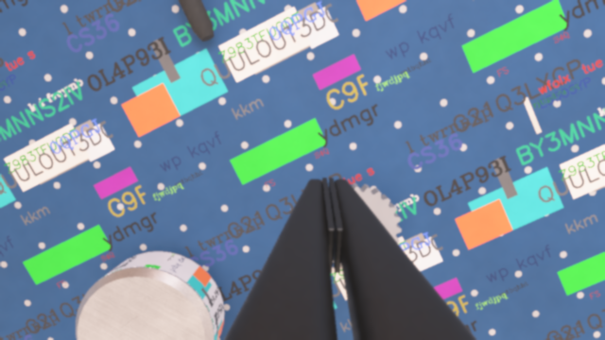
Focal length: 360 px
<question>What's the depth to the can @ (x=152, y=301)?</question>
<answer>21.2 cm</answer>
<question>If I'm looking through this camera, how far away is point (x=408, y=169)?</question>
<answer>23.3 cm</answer>
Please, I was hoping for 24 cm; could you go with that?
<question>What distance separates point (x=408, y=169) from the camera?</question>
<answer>23.3 cm</answer>
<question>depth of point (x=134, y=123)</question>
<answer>23.3 cm</answer>
